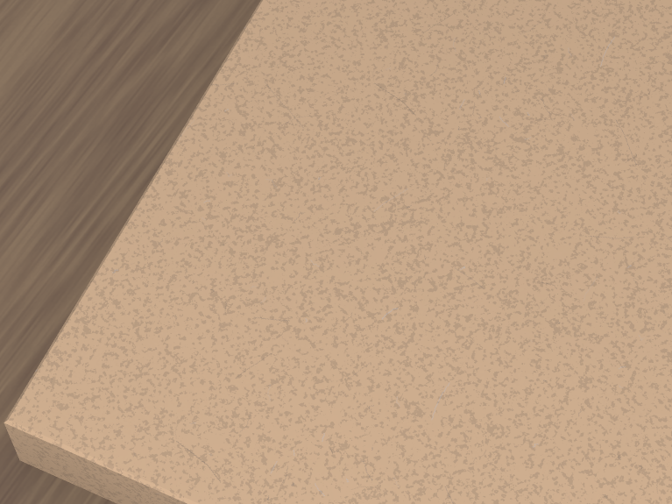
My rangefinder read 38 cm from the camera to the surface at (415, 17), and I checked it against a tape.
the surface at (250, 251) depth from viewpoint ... 35 cm
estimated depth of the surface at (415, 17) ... 38 cm
